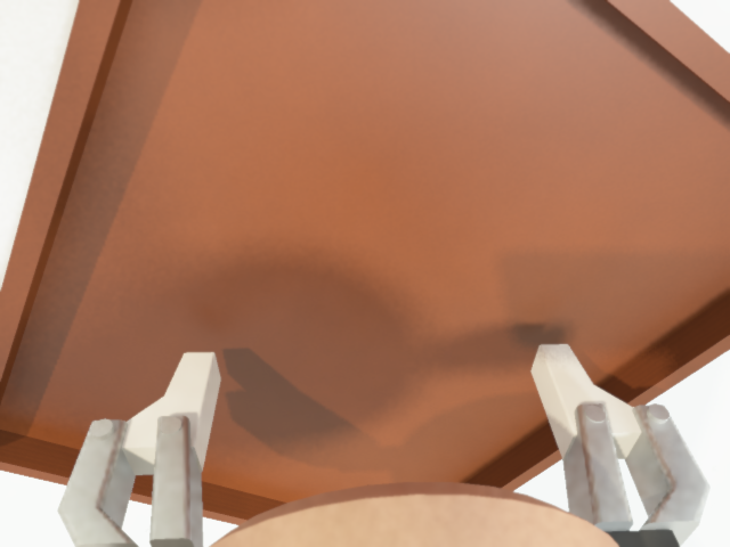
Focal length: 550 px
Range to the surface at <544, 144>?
11.8 centimetres
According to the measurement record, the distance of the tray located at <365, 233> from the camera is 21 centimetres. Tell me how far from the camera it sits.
21 centimetres
